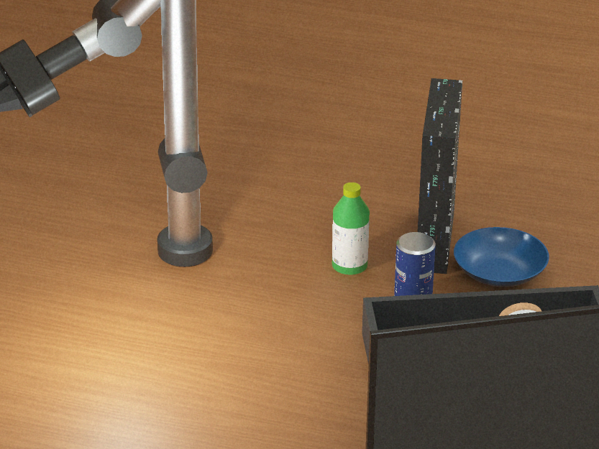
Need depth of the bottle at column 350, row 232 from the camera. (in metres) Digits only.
3.29

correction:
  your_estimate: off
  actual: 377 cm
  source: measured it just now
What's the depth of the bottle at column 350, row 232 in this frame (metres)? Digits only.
3.77

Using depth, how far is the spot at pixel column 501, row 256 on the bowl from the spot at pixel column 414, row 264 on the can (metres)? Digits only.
0.29

